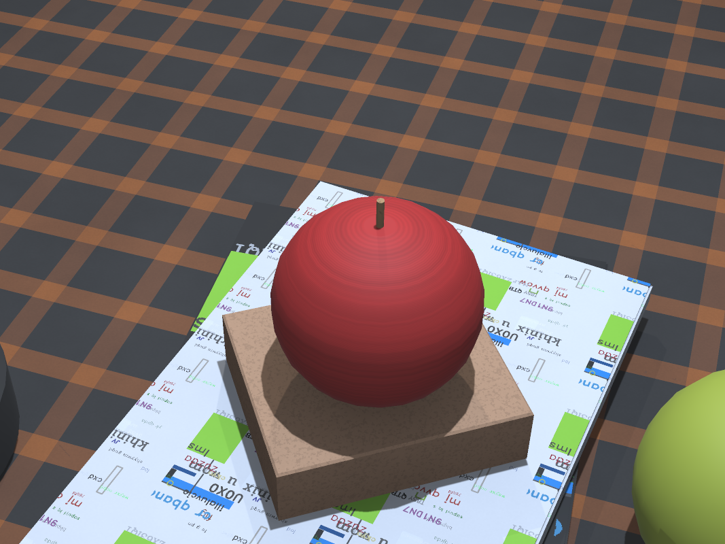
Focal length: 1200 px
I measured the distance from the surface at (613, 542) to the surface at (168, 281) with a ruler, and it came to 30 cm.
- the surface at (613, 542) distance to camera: 58 cm
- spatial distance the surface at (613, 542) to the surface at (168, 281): 30 cm
